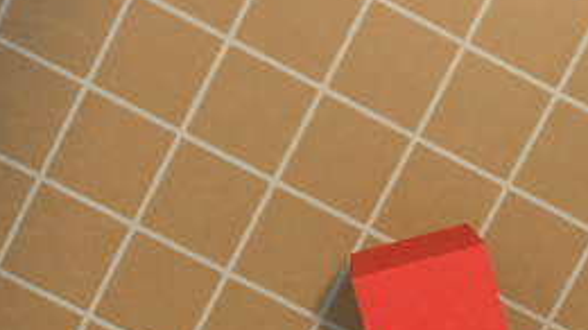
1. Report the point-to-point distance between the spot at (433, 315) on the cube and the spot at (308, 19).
~8 centimetres
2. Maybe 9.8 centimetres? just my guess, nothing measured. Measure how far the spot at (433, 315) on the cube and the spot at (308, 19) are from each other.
~8 centimetres
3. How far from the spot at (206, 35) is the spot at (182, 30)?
~0.6 centimetres
